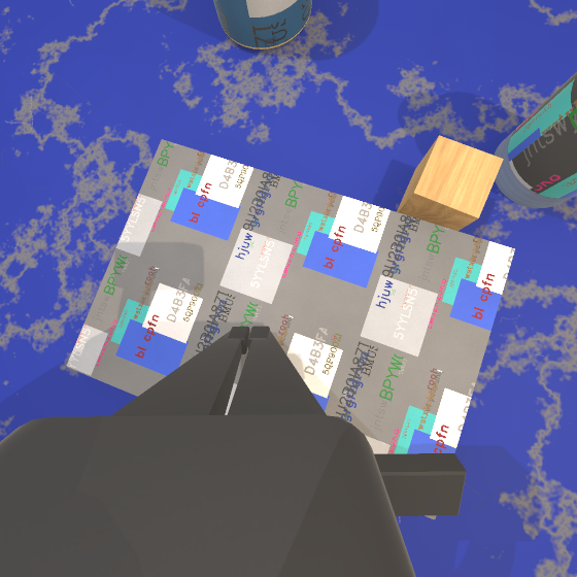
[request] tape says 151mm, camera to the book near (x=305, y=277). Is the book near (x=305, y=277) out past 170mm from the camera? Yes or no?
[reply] no
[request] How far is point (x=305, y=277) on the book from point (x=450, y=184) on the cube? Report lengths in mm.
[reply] 81mm
